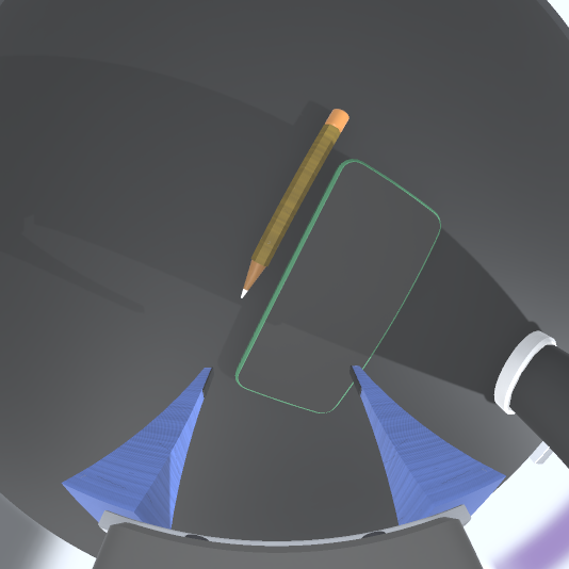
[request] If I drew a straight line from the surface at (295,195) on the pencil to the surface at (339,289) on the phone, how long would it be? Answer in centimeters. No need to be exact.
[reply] 5 cm
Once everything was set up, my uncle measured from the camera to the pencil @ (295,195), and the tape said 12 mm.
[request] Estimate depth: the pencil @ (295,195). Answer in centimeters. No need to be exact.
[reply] It looks closer to 12 cm, so I'd double-check that 12 mm.
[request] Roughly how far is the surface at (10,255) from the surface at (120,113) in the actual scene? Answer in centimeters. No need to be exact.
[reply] 15 cm
